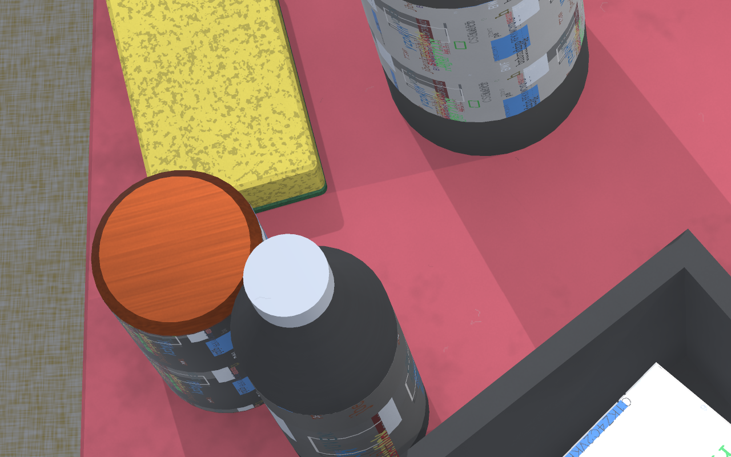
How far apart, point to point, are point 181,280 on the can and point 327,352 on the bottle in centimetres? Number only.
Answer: 7.8
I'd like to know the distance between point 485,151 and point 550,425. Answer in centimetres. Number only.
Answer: 14.6
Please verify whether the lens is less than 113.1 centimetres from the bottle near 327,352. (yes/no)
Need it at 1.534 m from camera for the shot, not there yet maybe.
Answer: yes
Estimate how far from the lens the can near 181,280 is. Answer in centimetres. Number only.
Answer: 94
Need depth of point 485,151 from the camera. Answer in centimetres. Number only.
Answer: 106.6
